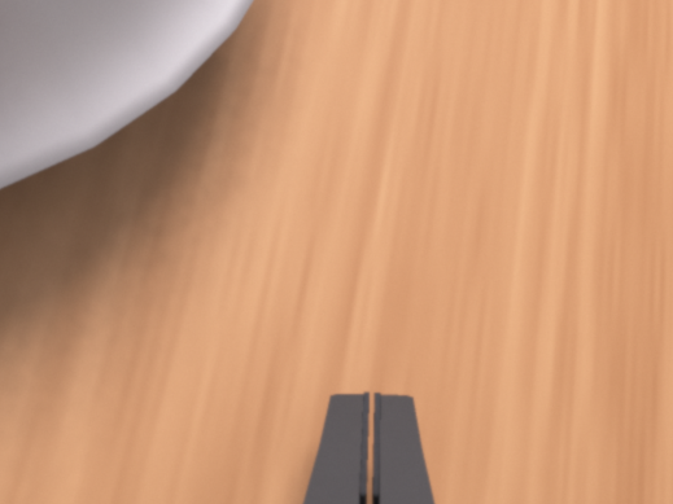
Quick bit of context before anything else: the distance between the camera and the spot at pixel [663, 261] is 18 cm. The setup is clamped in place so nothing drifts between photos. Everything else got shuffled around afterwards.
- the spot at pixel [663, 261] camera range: 18 cm
